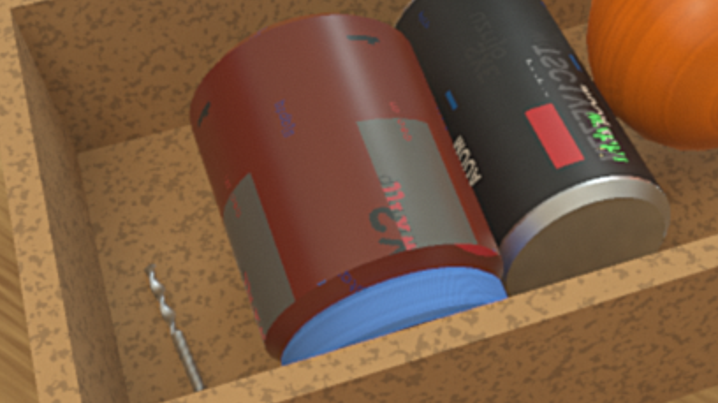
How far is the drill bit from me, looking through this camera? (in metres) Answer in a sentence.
The camera is separated from the drill bit by 0.362 metres.
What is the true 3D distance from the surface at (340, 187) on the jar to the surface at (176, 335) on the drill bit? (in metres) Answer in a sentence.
The 3D distance between the surface at (340, 187) on the jar and the surface at (176, 335) on the drill bit comes to 0.107 metres.
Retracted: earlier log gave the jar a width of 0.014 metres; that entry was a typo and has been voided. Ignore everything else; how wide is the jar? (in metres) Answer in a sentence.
Edge to edge, the jar spans 0.074 metres.
